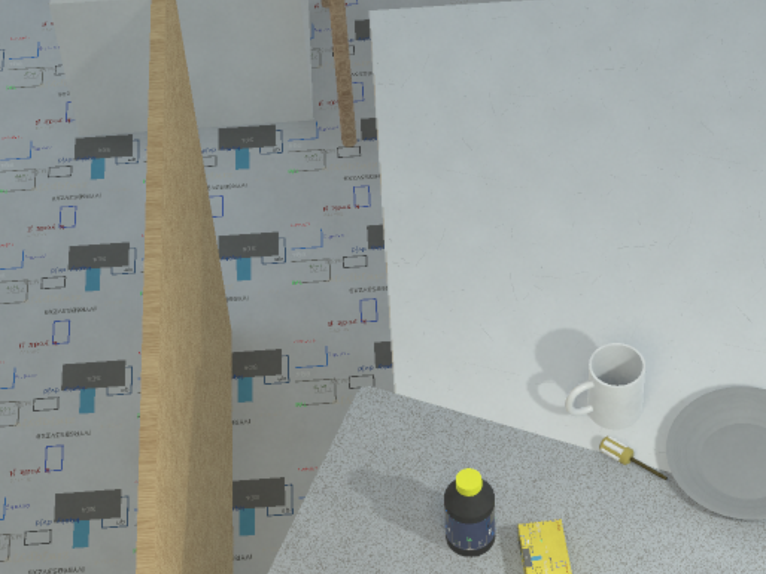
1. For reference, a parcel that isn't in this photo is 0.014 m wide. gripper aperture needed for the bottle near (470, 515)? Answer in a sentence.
The bottle near (470, 515) has a width of 0.06 m.
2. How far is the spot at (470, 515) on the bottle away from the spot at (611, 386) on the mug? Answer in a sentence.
The distance from the spot at (470, 515) on the bottle to the spot at (611, 386) on the mug is 0.25 m.
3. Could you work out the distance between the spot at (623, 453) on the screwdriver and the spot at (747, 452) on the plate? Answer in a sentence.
The spot at (623, 453) on the screwdriver and the spot at (747, 452) on the plate are 0.15 m apart.
